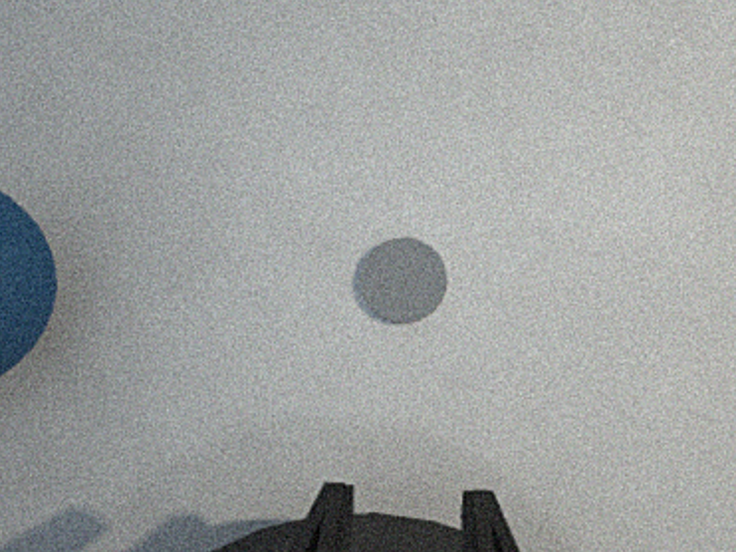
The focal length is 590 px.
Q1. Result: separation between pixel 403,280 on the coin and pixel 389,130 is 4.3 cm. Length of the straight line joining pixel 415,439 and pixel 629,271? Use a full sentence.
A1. From pixel 415,439 to pixel 629,271 it is 6.7 cm.

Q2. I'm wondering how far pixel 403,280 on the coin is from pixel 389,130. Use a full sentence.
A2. A string stretched from pixel 403,280 on the coin to pixel 389,130 would measure 4.3 cm.

